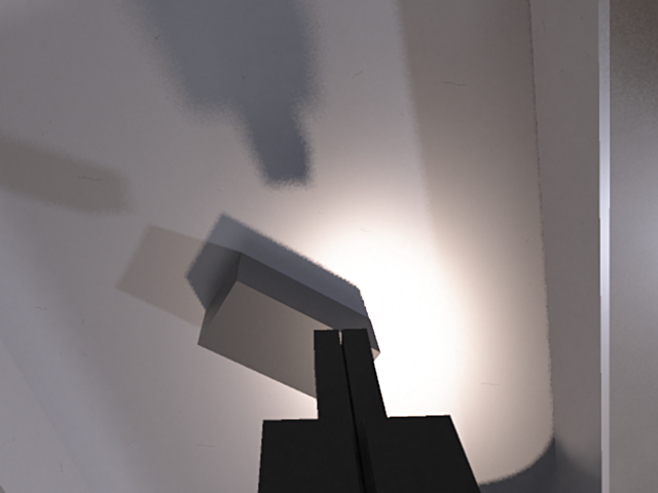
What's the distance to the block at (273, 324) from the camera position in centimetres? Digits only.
16.3
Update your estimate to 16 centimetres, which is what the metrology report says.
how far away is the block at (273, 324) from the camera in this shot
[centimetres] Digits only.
16
